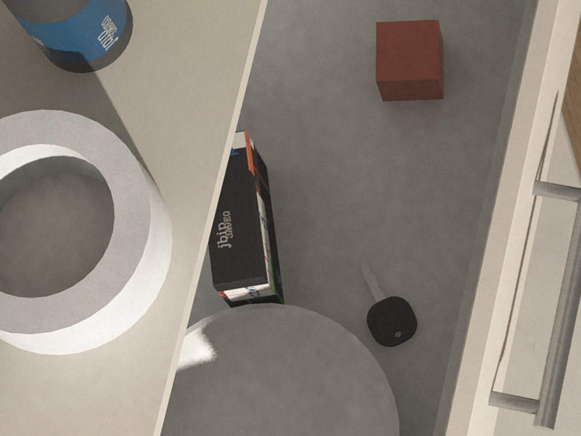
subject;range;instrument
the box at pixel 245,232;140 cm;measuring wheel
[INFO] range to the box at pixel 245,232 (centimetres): 140
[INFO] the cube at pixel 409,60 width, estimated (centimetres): 5
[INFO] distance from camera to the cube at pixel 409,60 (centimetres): 146.7
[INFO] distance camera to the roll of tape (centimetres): 124.5
